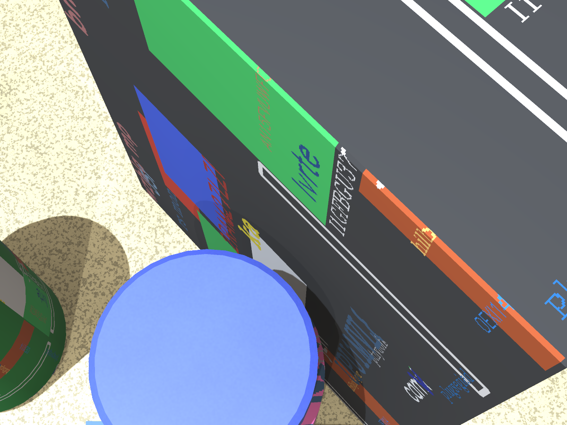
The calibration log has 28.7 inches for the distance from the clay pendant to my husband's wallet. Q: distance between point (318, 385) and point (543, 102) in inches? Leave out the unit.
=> 4.1
